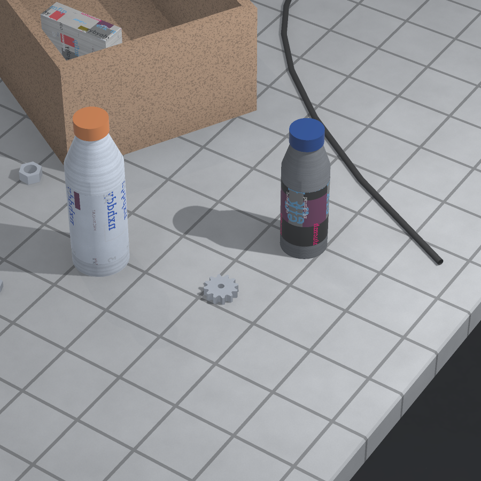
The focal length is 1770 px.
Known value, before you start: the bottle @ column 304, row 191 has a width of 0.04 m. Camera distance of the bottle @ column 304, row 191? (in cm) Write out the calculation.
Actual span ≈ 4.0 cm (as stated)
Edges: (280, 187), (329, 189)
Apparent span = √((329 − 280)² + (189 − 187)²) = 49 px
Distance from the camera = focal length × actual span ÷ apparent span = 1770 × 4.0 ÷ 49 = 144.5 cm
